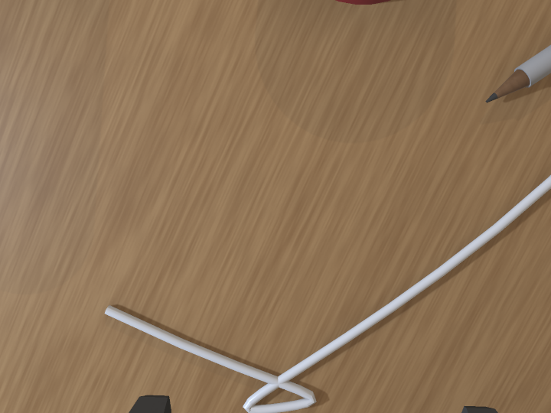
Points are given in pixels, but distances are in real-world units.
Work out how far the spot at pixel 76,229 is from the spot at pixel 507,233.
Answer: about 27.6 cm
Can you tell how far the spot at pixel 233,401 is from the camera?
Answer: about 31.4 cm
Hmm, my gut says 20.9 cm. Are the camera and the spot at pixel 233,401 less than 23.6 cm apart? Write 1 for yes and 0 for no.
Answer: 0
